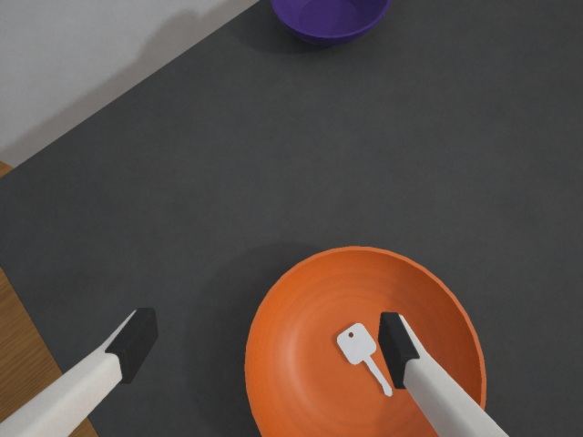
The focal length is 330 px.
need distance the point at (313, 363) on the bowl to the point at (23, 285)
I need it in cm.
26.3
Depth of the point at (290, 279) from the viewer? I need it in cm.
24.7
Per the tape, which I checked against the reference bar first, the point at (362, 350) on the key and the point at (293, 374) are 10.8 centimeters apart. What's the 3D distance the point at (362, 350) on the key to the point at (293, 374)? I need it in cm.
10.8
